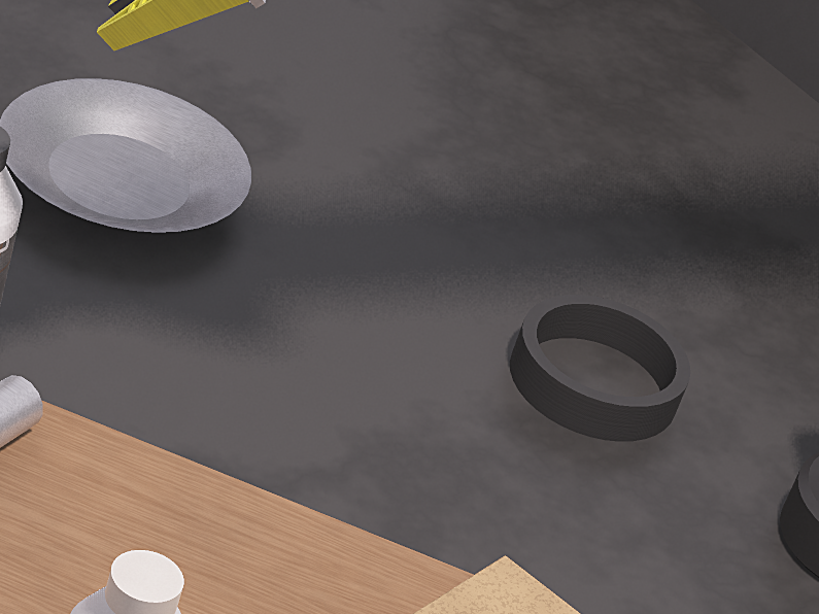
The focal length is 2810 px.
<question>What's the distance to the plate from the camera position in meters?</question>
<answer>1.56m</answer>
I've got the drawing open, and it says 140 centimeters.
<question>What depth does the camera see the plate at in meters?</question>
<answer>1.4m</answer>
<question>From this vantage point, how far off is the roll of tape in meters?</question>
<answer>1.29m</answer>
